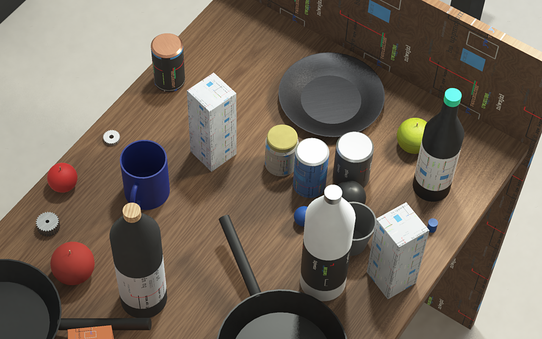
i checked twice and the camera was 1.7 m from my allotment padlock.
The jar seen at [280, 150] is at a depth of 2.36 m.
